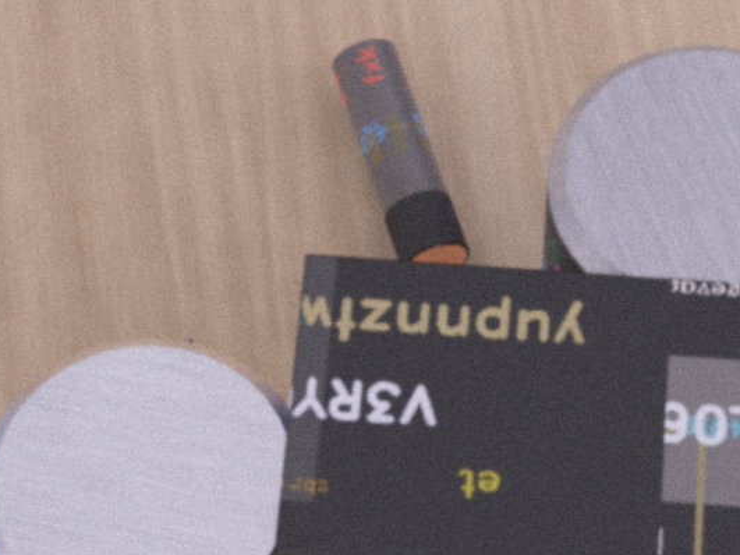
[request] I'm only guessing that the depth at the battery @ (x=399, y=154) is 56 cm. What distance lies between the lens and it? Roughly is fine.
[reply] approximately 94 cm
